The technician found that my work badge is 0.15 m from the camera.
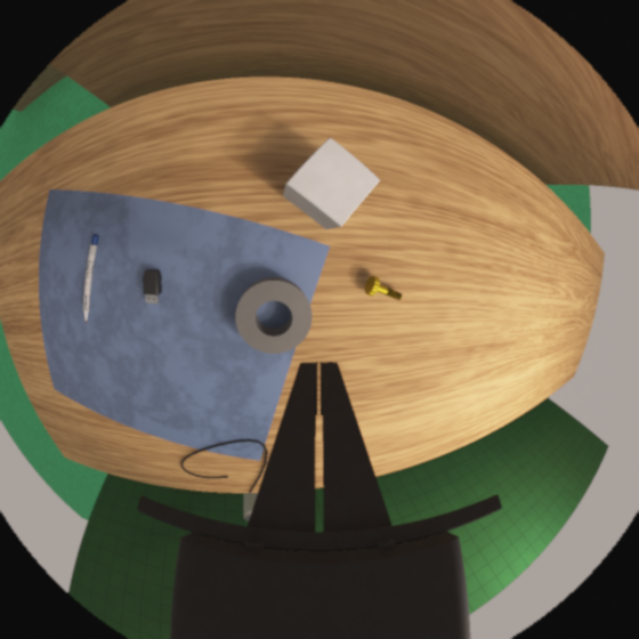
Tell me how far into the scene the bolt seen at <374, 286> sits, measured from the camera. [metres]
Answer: 0.203 m
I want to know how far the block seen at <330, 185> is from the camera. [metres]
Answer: 0.14 m
